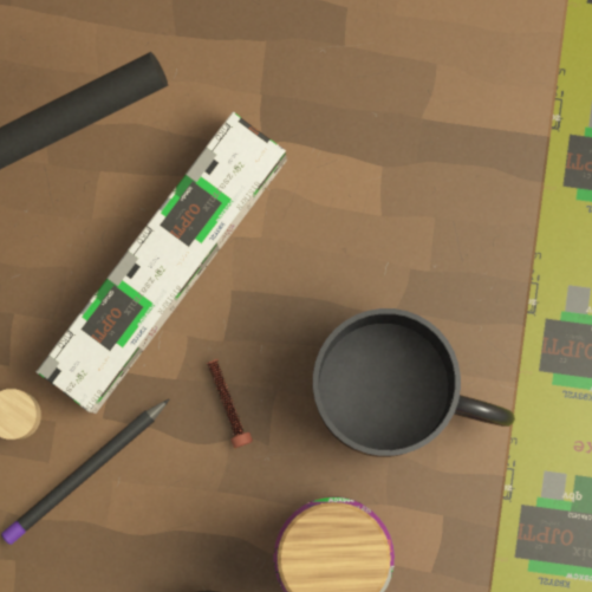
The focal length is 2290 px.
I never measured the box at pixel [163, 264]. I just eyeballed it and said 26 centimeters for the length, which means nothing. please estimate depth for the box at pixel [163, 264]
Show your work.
Real span ≈ 19.5 cm
Edges: (65, 393), (262, 132)
Span in pixels = √((262 − 65)² + (393 − 132)²) = 327 px
Depth = focal length × real span ÷ span in pixels = 2290 × 19.5 ÷ 327 = 136.6 cm
